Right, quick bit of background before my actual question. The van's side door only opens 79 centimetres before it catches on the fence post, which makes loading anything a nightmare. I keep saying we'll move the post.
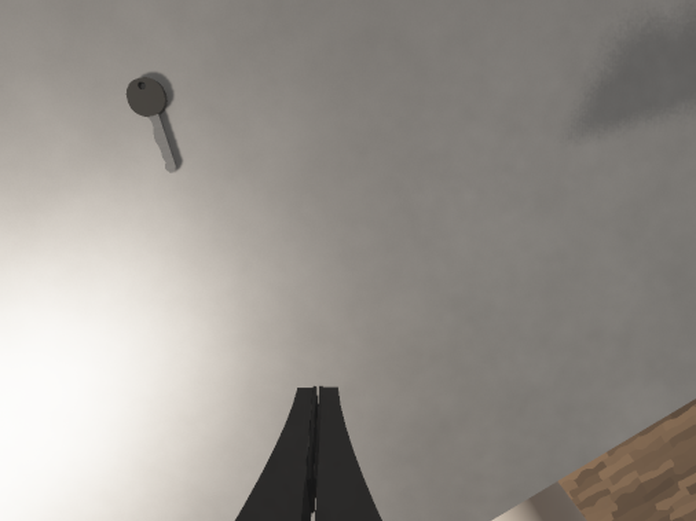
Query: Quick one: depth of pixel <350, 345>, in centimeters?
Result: 26.2 centimetres
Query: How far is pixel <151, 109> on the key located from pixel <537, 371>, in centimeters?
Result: 28.2 centimetres
